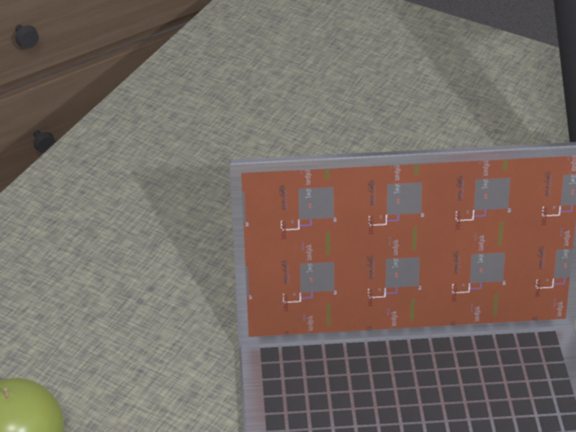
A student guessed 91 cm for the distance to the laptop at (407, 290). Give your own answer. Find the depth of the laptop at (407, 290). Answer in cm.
Maybe 119.3 cm.

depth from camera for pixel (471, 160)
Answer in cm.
That's 113.2 cm.

